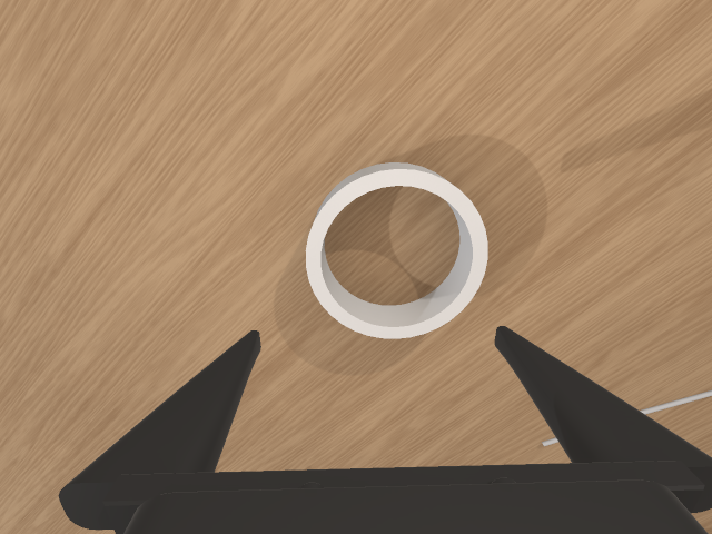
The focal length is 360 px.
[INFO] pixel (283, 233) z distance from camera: 8 inches
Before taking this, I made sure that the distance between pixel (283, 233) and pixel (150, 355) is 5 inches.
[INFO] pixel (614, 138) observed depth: 7 inches
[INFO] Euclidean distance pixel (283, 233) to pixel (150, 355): 5 inches
